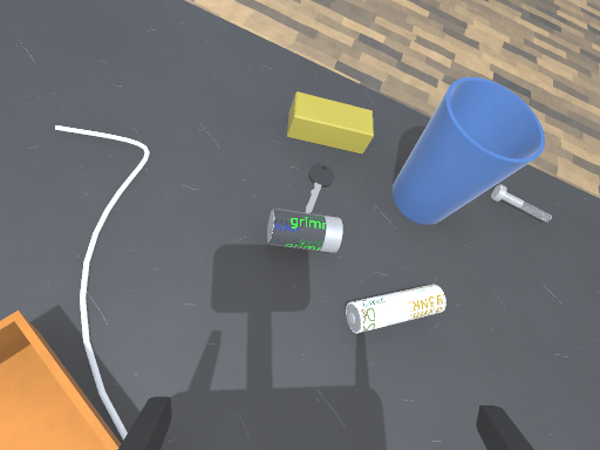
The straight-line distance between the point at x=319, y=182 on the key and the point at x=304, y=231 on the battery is 6.6 cm.
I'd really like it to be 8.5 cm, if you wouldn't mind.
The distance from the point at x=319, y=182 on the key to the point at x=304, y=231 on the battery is 6.6 cm.
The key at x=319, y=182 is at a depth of 34.2 cm.
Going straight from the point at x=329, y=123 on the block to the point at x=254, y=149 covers 6.5 cm.
